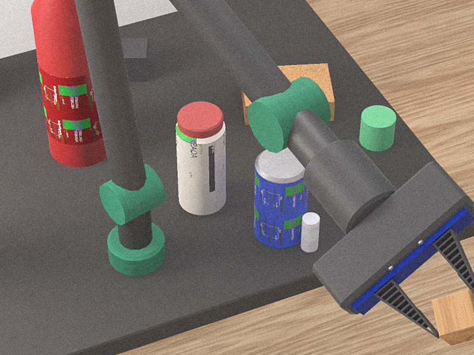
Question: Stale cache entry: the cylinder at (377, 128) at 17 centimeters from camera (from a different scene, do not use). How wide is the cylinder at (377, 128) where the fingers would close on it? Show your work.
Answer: Distance from the camera ~ 175.1 cm
Edge pixels: (360, 126), (394, 130)
Size in pixels = sqrt((394 - 360)**2 + (130 - 126)**2) = 34 px
Focal length ~ 1310 px
Physical size = distance from the camera * size in pixels / focal length = 175.1 * 34 / 1310 = 4.5 cm
